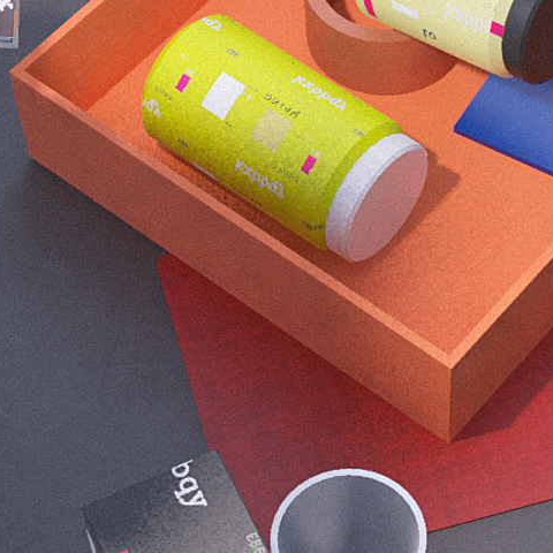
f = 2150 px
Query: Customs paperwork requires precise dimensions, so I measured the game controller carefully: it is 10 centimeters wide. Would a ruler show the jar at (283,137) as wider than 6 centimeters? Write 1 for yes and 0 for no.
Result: 1
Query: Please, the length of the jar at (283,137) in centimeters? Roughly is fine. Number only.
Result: 16
